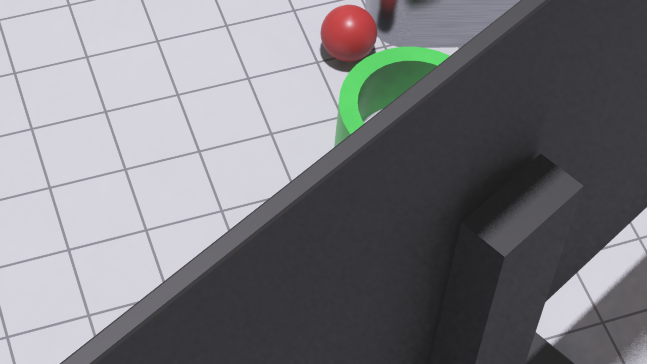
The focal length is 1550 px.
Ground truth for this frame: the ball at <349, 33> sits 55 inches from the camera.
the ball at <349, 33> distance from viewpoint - 55 inches
